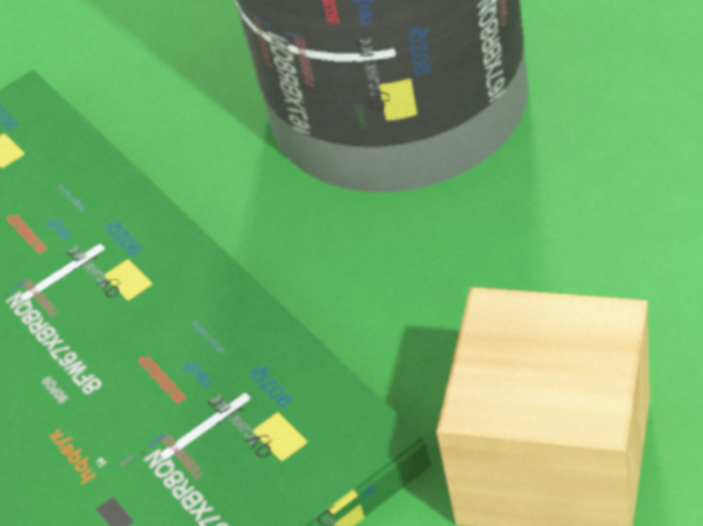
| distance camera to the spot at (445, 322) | 331 mm |
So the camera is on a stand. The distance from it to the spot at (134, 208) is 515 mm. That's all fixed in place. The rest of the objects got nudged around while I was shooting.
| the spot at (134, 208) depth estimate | 515 mm |
